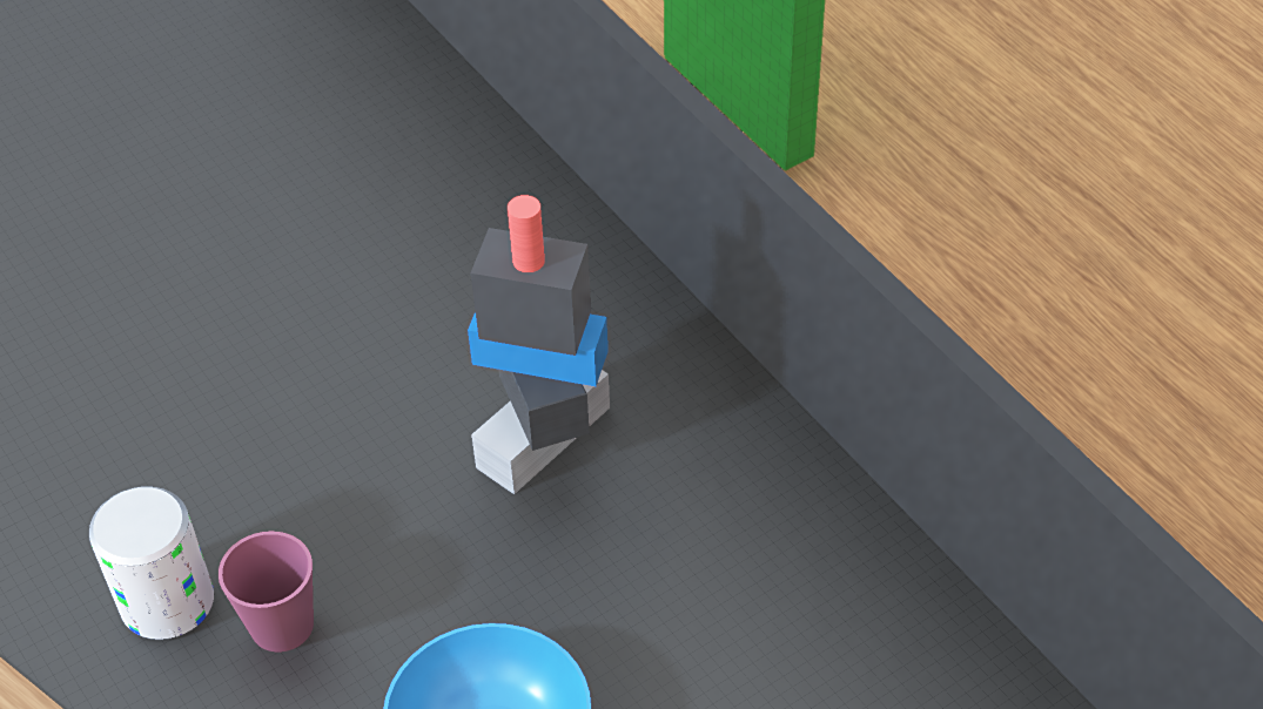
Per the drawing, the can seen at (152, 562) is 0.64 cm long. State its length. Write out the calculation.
0.64 cm can't be right, so I'll go by the picture.
Distance ≈ 150.9 cm
Edge pixels: (126, 491), (176, 636)
Size in the image = √((176 − 126)² + (636 − 491)²) = 153 px
Focal length ≈ 1960 px
Actual size = distance × size in the image ÷ focal length = 150.9 × 153 ÷ 1960 = 11.8 cm
